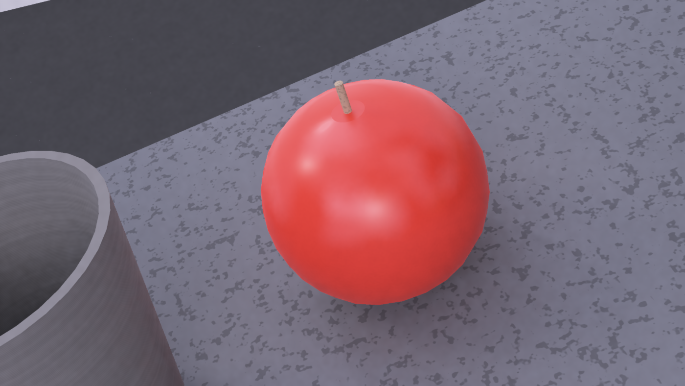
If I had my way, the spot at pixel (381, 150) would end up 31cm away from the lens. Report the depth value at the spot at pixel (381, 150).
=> Its depth is about 26.8cm.
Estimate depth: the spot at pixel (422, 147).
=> The camera is 27cm from the spot at pixel (422, 147).
